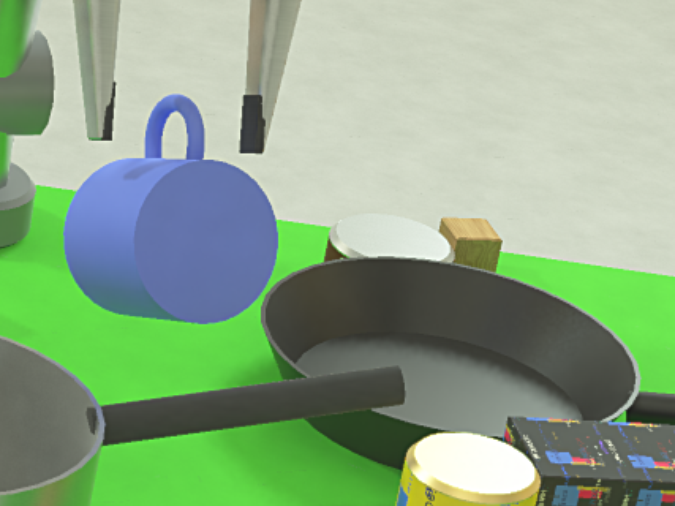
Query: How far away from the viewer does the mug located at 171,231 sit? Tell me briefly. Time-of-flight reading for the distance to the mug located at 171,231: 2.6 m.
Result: It's 2.6 m away.
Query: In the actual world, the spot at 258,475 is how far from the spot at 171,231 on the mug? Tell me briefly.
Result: I get 0.28 m.
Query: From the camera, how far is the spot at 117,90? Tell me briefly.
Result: The depth is 5.89 m.
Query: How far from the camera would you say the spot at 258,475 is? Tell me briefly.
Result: Depth: 2.79 m.
